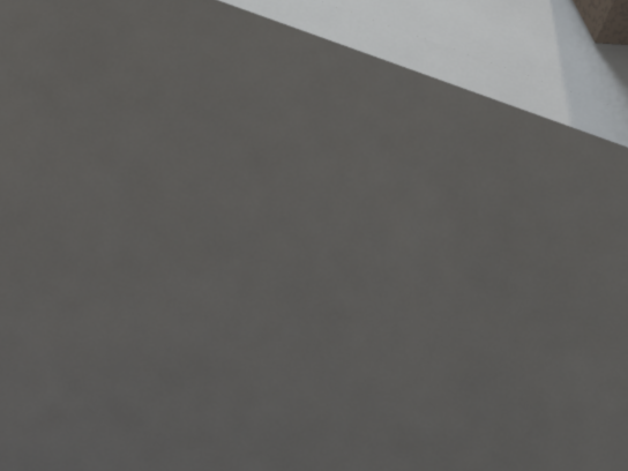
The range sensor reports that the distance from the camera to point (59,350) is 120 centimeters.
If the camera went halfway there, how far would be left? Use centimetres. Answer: 60
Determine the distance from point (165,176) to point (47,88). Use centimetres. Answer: 3.8
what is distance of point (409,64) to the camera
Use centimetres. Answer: 113.3
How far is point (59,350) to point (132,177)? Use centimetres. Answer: 6.2
